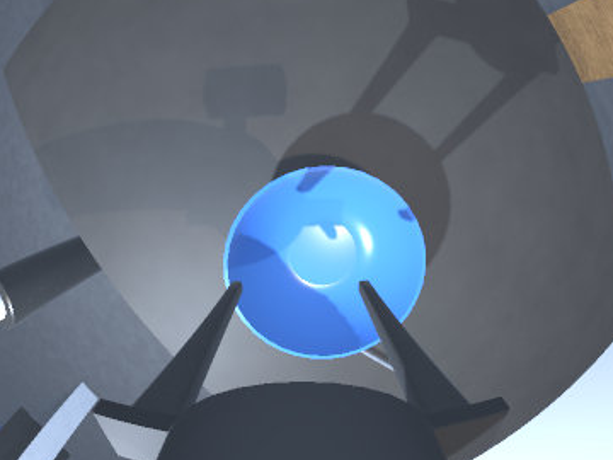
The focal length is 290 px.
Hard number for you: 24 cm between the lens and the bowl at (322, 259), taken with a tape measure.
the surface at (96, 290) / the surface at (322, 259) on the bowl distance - 128.8 cm
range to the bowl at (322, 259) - 24 cm
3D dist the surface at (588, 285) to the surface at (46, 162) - 68.4 cm
